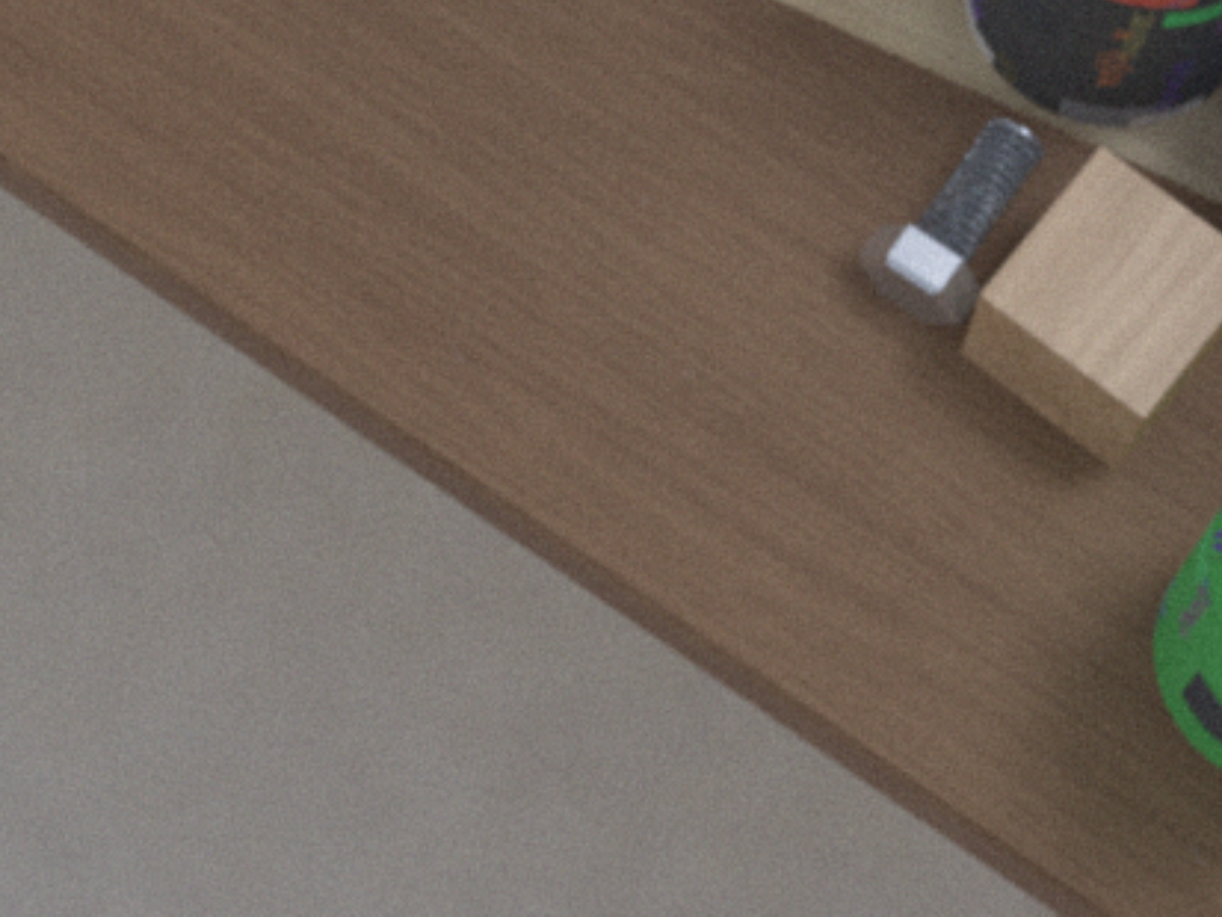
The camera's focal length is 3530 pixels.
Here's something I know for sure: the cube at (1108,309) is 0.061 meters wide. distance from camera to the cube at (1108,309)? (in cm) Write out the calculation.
Physical size ≈ 6.1 cm, as given
Edge pixels: (1023, 242), (1193, 371)
Size in the image = sqrt((1193 - 1023)^2 + (371 - 242)^2) = 213 px
Depth = focal length * physical size / size in the image = 3530 * 6.1 / 213 = 101.1 cm
